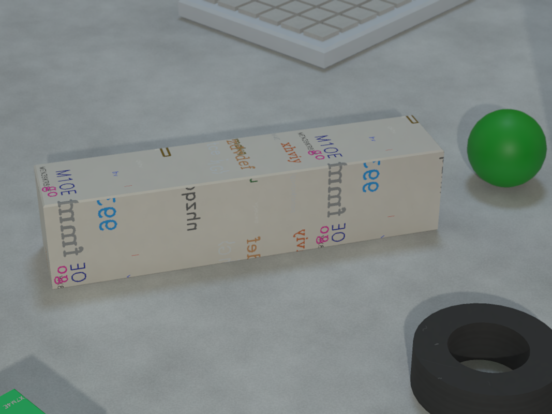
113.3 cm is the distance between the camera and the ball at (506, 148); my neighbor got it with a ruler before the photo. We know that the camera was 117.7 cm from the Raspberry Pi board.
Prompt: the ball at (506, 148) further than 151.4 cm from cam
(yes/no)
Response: no

